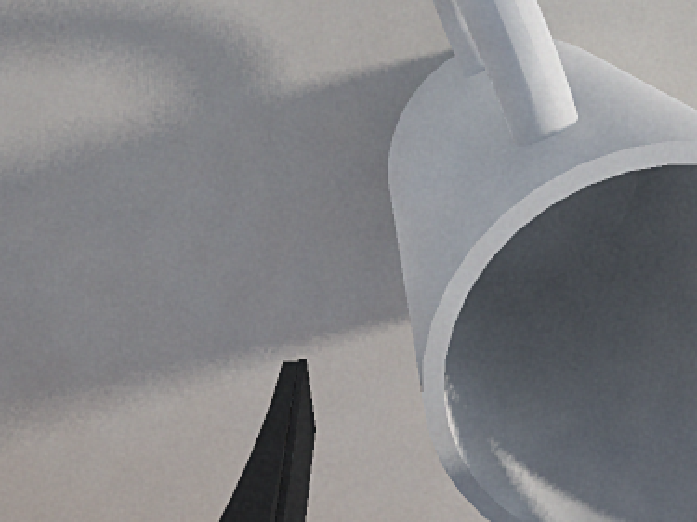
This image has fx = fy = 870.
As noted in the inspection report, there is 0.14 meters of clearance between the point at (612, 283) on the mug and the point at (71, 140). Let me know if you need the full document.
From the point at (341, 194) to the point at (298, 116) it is 0.023 meters.
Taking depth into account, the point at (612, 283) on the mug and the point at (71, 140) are 0.14 meters apart.
